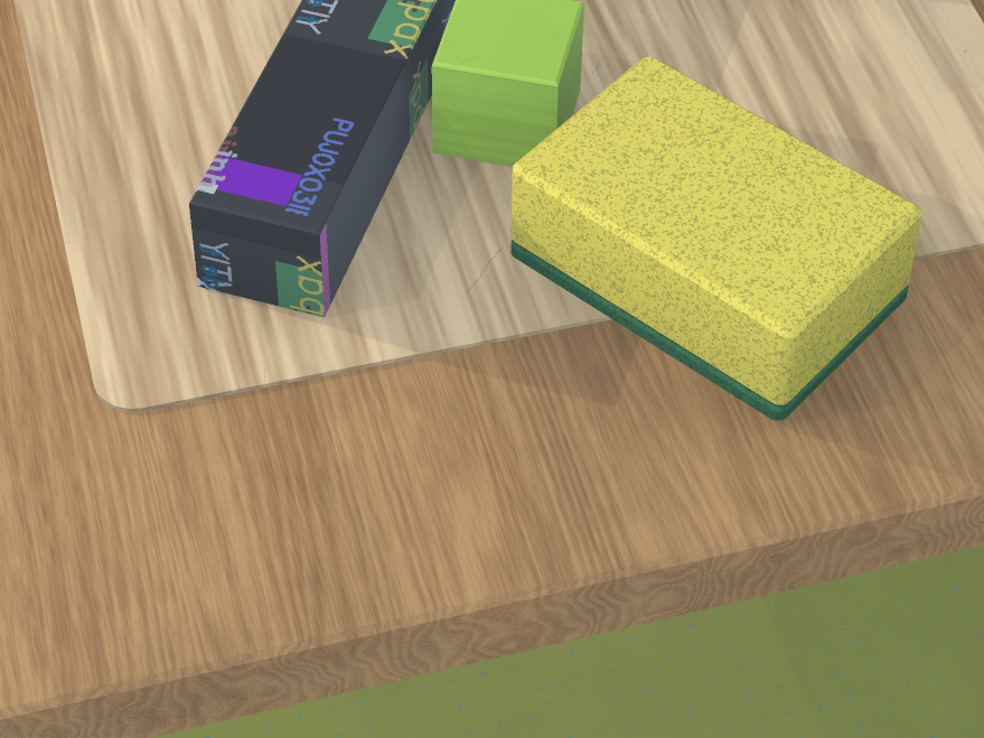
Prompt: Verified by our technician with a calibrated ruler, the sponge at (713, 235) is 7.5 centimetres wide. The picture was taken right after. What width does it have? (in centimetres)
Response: 7.5

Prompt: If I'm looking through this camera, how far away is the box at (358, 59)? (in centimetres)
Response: 79.9

